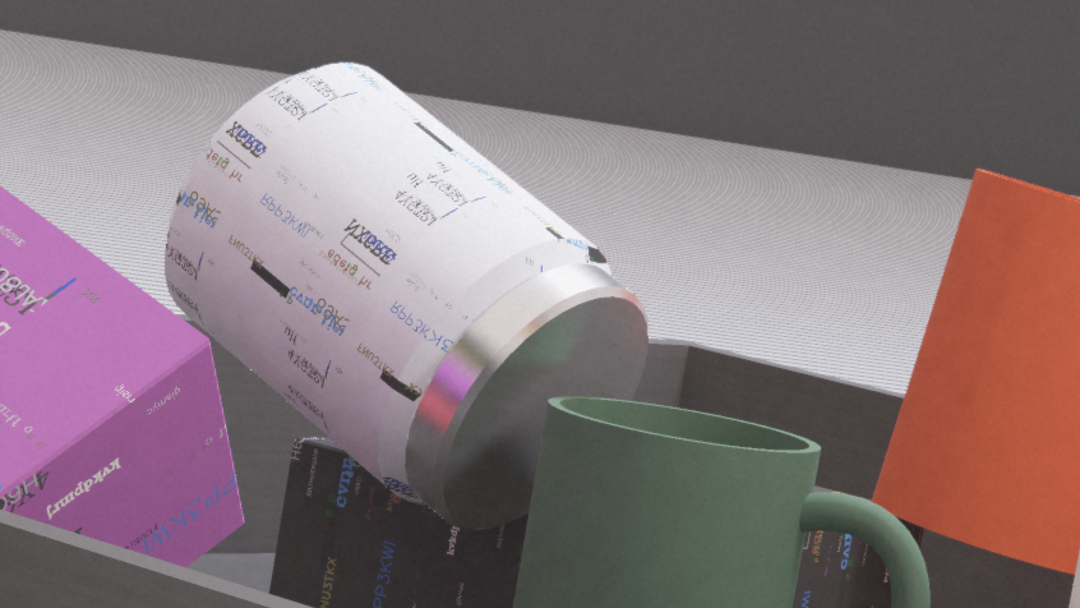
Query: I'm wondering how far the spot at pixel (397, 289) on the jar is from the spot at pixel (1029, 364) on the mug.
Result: 0.214 m
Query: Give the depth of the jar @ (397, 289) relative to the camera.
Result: 1.135 m
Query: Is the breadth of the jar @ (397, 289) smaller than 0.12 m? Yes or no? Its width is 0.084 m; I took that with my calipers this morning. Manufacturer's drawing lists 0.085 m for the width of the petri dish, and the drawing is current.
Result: Yes
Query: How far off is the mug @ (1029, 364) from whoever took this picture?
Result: 1.248 m
